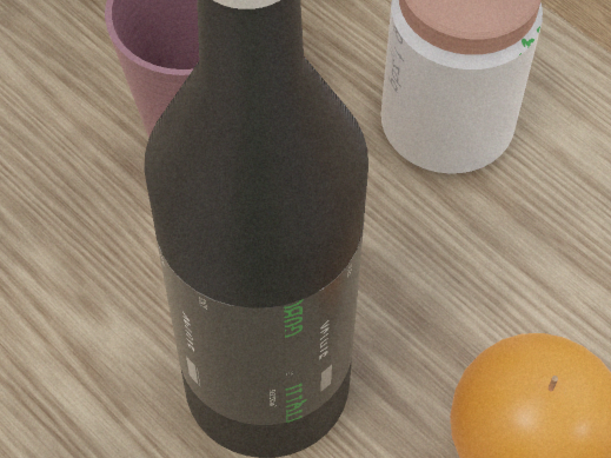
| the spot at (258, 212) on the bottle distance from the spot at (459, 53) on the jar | 0.195m |
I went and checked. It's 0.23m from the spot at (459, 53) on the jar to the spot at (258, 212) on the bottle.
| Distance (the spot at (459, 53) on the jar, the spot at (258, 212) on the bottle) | 0.23m |
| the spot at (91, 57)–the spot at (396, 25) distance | 0.22m |
